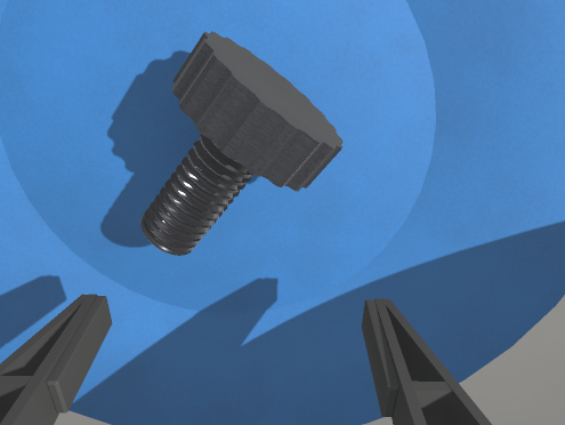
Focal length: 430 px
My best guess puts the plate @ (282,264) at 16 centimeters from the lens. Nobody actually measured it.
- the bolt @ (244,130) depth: 8 centimeters
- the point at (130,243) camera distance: 13.8 centimeters
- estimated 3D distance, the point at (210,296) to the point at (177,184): 5.7 centimeters
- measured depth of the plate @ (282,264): 14 centimeters
